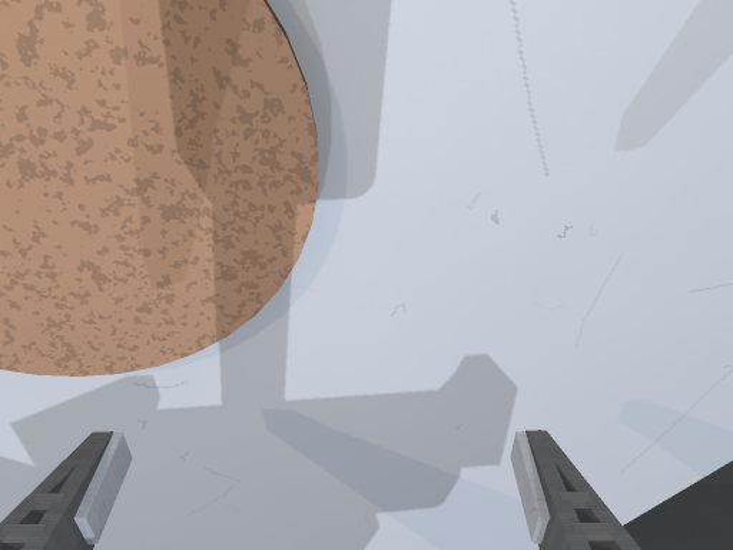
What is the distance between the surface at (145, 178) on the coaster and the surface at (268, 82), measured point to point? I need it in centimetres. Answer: 2.7
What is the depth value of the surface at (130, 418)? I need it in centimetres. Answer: 13.5
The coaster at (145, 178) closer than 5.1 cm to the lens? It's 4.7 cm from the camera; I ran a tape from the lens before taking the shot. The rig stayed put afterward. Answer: Yes.
